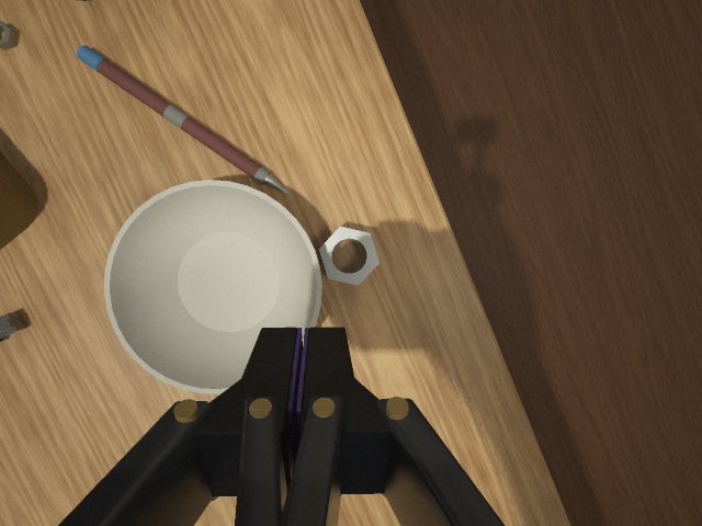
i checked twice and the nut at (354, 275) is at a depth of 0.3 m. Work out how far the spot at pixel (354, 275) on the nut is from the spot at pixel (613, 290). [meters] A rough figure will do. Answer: 1.19
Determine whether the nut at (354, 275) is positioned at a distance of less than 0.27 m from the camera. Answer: No.
